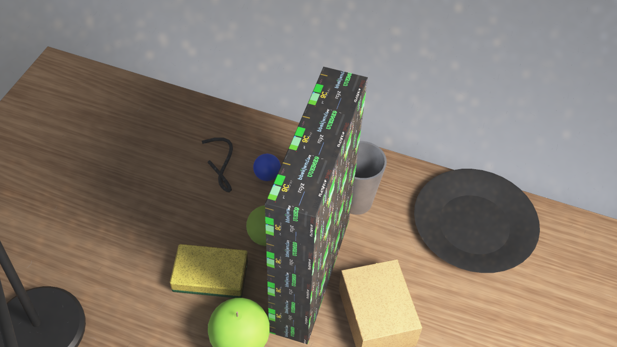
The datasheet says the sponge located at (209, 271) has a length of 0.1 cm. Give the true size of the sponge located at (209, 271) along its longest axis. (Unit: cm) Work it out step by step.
0.1 cm can't be right, so I'll go by the picture.
Distance from the camera ≈ 101.8 cm
Edges: (173, 267), (245, 274)
Size in the image = √((245 − 173)² + (274 − 267)²) = 72 px
Focal length ≈ 730 px
True size = distance from the camera × size in the image ÷ focal length = 101.8 × 72 ÷ 730 = 10.0 cm
